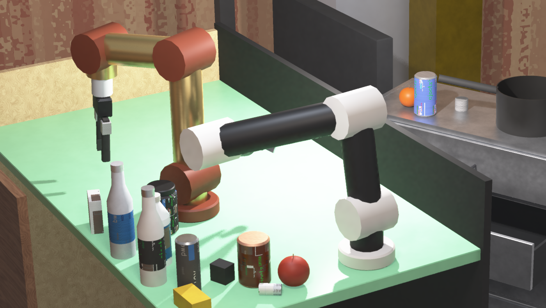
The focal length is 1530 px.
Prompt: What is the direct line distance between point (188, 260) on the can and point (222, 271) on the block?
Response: Approx. 0.11 metres.

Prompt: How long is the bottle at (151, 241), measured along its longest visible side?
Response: Approx. 0.24 metres.

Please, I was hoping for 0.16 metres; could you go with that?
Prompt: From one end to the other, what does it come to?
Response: Approx. 0.24 metres.

